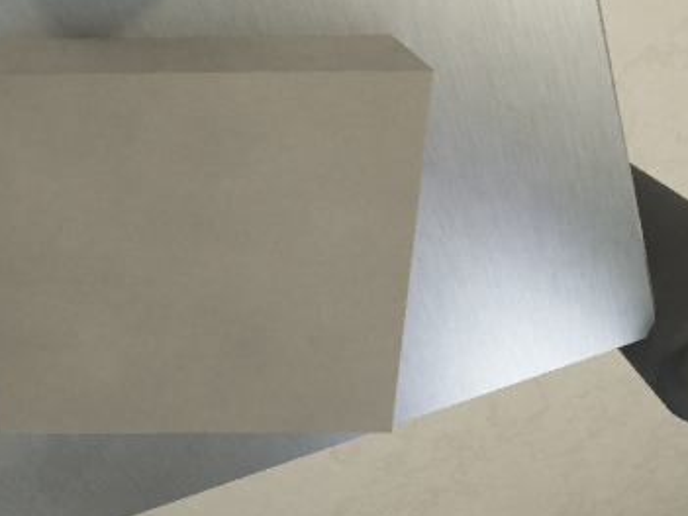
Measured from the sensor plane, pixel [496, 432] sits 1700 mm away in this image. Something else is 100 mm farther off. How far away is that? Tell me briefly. That comes to 1800 mm.
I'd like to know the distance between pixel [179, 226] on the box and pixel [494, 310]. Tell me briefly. The straight-line distance between pixel [179, 226] on the box and pixel [494, 310] is 222 mm.
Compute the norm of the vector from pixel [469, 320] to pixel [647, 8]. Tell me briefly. Between pixel [469, 320] and pixel [647, 8], the distance is 1109 mm.
